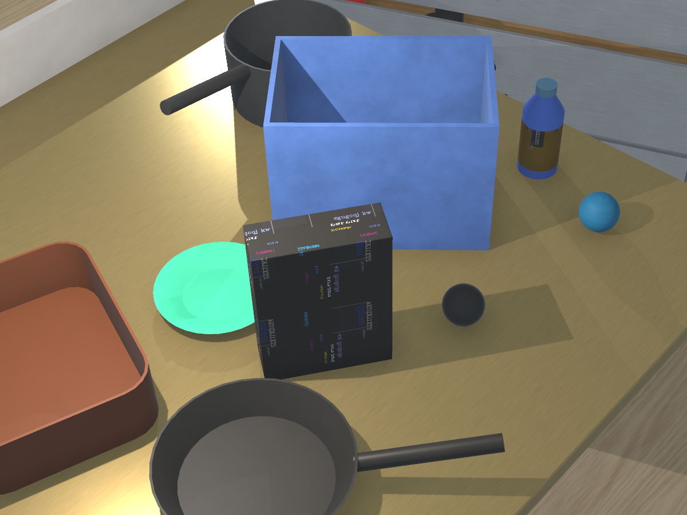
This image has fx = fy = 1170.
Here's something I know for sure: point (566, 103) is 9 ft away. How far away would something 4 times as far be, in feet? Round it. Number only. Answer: 36
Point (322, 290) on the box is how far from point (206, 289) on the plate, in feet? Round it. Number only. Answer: 1
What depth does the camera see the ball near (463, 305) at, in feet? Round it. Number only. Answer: 5
